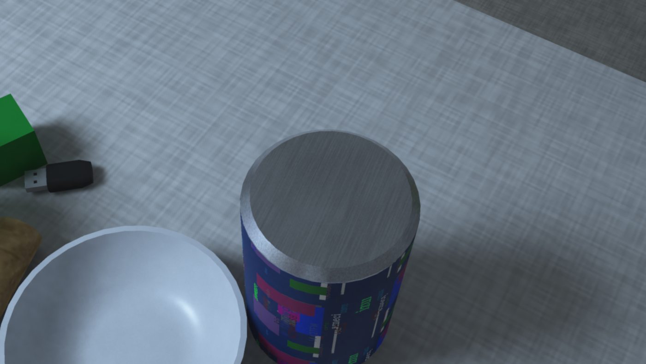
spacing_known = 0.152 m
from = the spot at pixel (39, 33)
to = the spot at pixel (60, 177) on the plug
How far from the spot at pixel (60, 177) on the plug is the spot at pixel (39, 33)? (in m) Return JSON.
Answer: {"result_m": 0.152}
